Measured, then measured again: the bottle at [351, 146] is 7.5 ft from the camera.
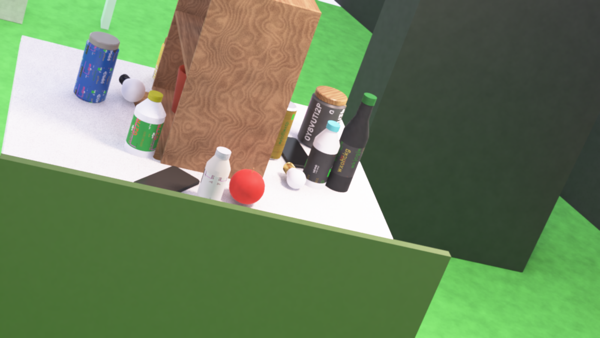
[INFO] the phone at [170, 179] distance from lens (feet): 6.9
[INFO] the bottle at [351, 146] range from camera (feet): 7.5
